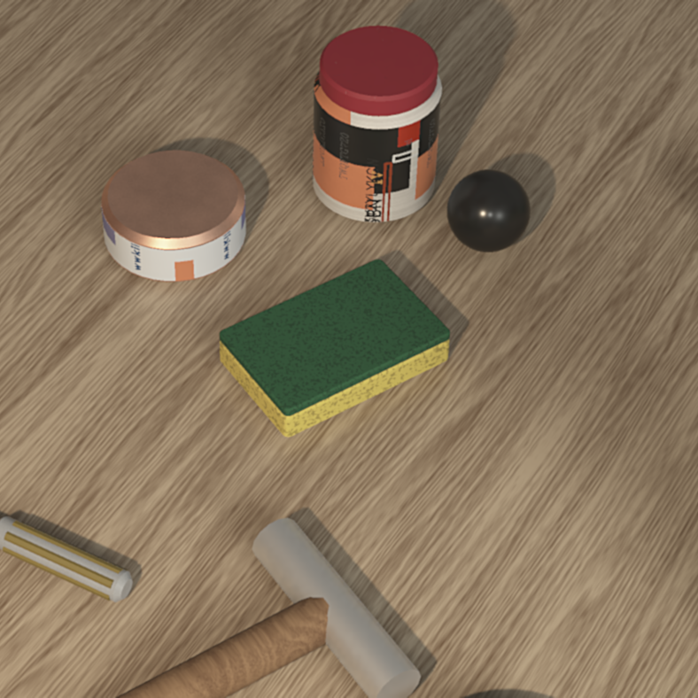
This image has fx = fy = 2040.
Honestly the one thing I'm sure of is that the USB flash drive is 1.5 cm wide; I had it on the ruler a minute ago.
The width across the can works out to 8.3 cm.
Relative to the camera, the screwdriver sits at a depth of 105.3 cm.
